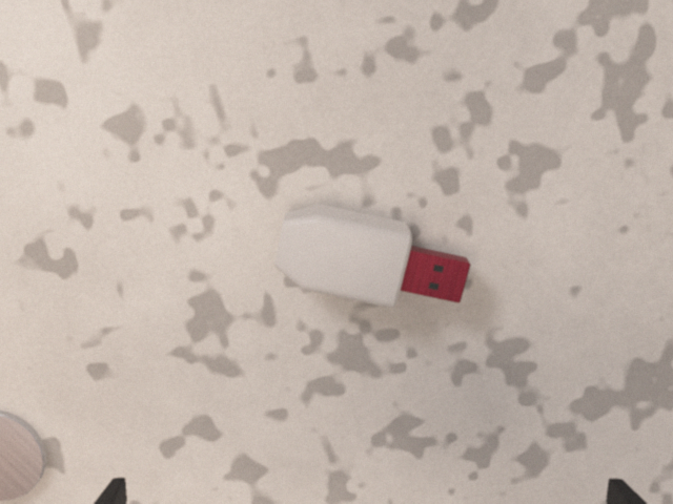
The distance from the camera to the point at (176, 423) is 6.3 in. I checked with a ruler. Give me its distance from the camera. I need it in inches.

6.3

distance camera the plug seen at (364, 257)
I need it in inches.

5.4

